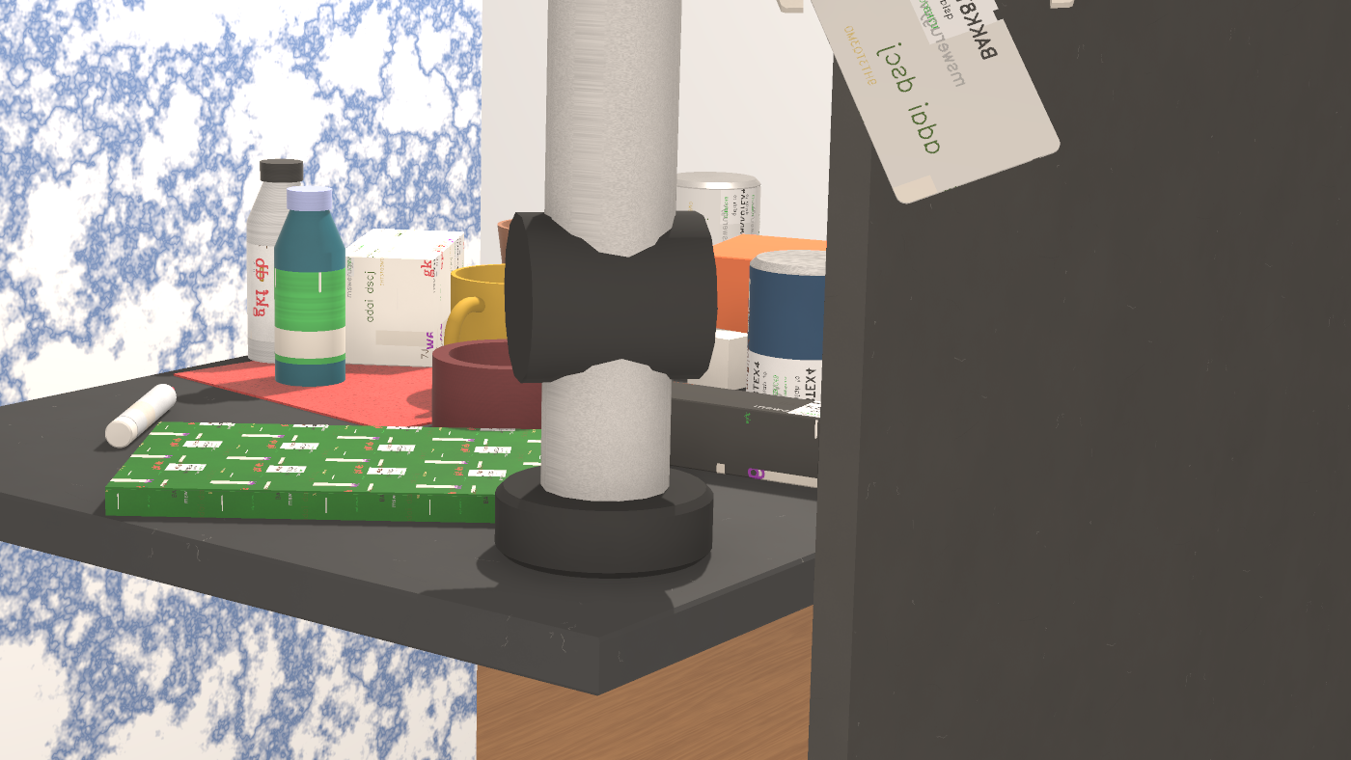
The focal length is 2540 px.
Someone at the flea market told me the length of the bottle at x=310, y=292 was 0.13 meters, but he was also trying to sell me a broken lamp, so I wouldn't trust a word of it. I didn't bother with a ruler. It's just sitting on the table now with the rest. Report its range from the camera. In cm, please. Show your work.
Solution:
Real span ≈ 13.3 cm
Edge pixels: (309, 186), (309, 386)
Span in pixels = 386 - 186 = 200 px
Distance = focal length · real span / span in pixels = 2540 · 13.3 / 200 = 168.9 cm
